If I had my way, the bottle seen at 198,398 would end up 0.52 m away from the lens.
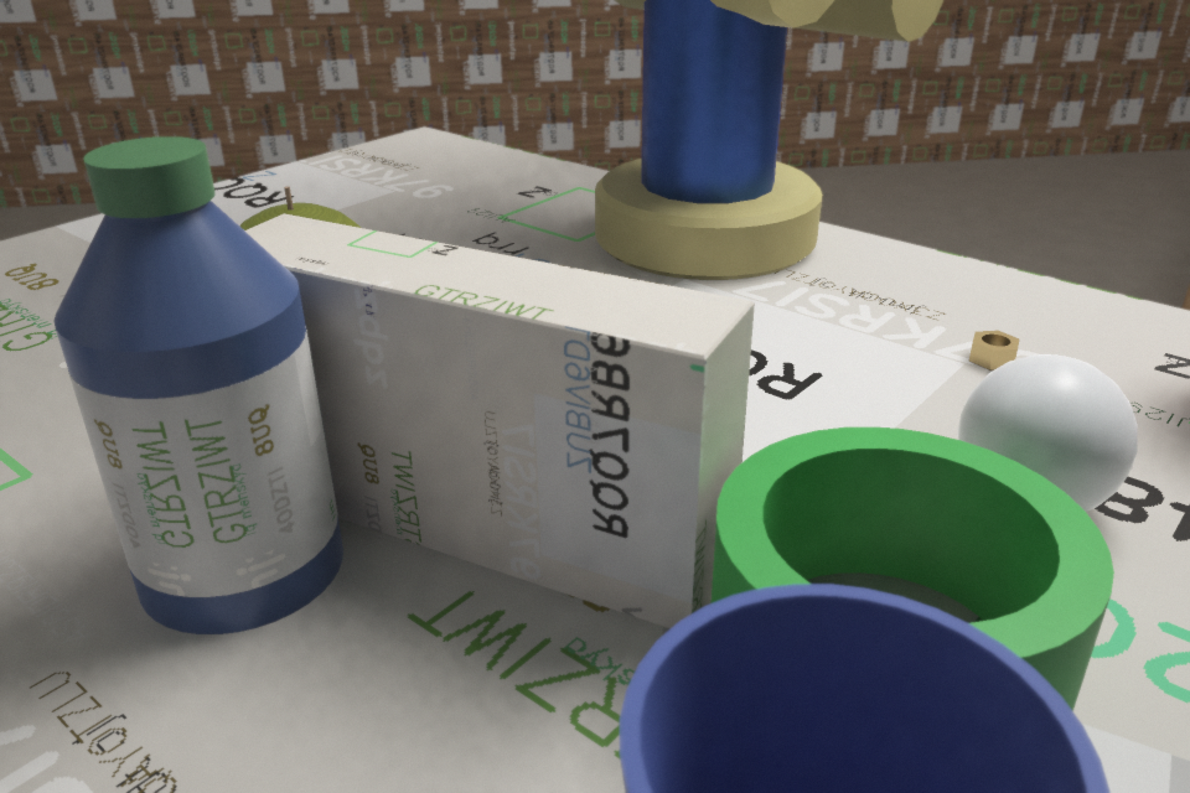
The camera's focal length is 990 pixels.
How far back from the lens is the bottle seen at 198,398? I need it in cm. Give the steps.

Real span ≈ 14.6 cm
Opposite edges: (127, 140), (270, 622)
Span in pixels = sqrt((270 - 127)^2 + (622 - 140)^2) = 503 px
Distance = focal length * real span / span in pixels = 990 * 14.6 / 503 = 28.7 cm
